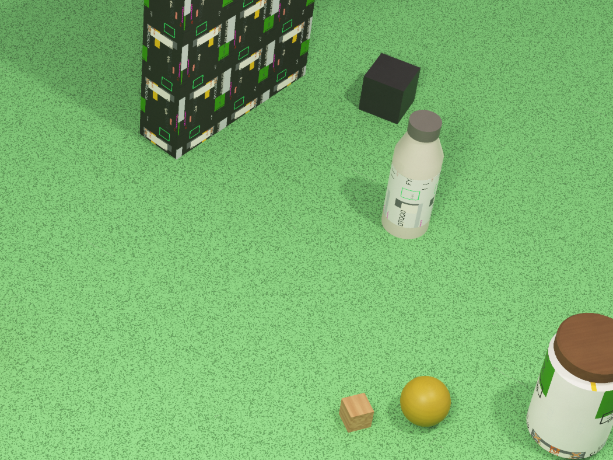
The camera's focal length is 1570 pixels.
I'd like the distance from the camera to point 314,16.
About 1.71 m.
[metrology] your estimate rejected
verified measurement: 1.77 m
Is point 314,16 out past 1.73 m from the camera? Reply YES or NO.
YES.
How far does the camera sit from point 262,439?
About 1.35 m.
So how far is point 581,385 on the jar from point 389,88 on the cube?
About 0.46 m.
